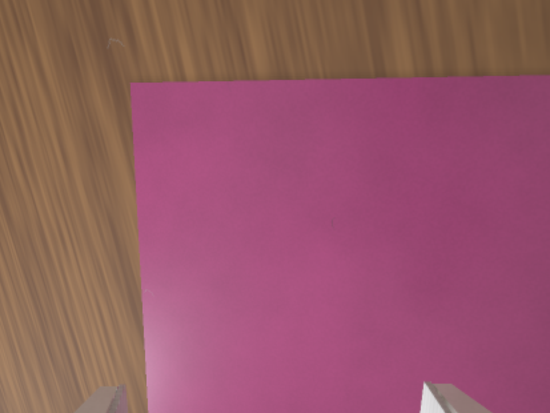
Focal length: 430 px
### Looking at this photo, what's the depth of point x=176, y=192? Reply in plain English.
Point x=176, y=192 sits 143 millimetres from the camera.

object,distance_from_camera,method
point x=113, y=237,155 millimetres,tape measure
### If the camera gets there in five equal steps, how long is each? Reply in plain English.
Going by the figure you gave, it's 31 millimetres.

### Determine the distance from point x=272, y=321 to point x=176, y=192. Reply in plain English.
Straight-line distance, point x=272, y=321 to point x=176, y=192: 55 millimetres.

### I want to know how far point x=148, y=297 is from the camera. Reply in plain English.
The distance from the camera to point x=148, y=297 is 157 millimetres.

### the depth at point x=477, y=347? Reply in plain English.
The range from the camera to point x=477, y=347 is 132 millimetres.

